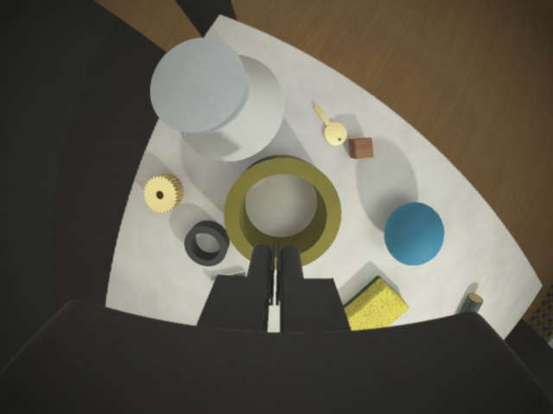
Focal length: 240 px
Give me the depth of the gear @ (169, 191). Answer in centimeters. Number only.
22.2

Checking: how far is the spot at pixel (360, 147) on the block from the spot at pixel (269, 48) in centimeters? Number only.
13.6

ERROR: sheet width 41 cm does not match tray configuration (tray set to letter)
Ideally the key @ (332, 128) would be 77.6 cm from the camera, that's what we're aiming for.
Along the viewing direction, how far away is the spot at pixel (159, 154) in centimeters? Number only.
23.3

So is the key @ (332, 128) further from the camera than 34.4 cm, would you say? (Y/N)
N

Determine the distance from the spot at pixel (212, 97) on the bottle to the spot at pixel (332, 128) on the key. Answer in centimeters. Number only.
18.6

